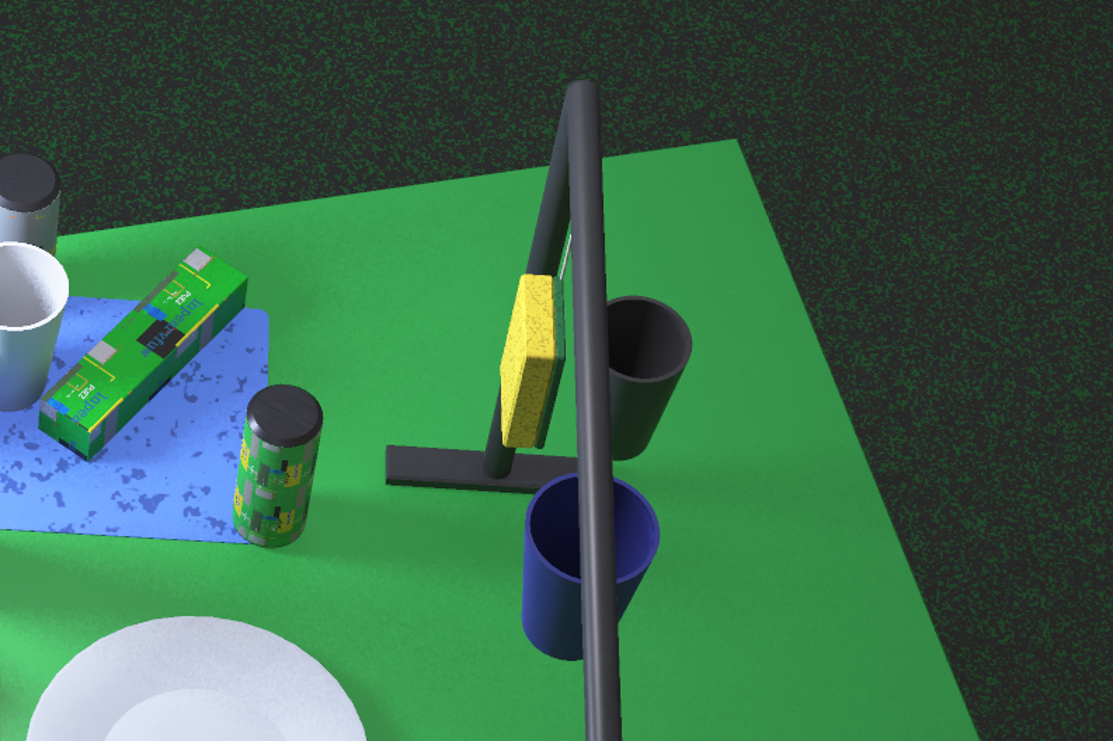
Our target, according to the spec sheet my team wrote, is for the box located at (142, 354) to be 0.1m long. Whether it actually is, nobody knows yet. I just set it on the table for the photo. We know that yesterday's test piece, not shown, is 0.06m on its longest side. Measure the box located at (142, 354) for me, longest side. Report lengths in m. 0.19
